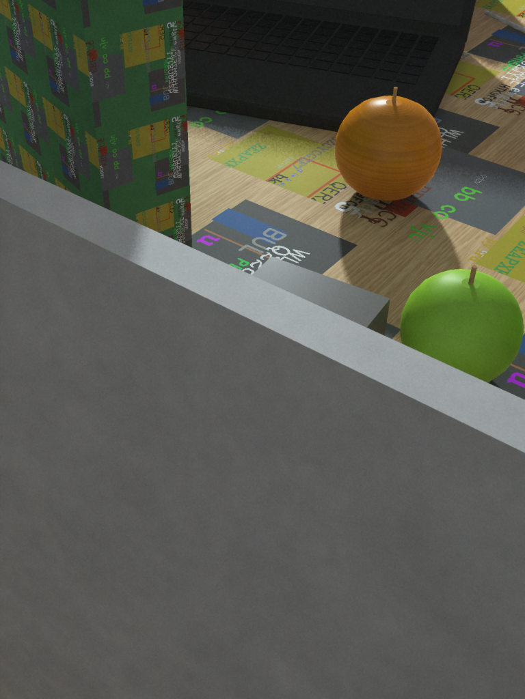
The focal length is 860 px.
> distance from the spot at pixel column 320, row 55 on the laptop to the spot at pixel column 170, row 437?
50.8 centimetres.
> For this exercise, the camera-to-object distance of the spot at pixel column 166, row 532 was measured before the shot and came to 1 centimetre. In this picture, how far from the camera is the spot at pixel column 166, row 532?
About 40 centimetres, going by the photo. Is 1 centimetre a typo?
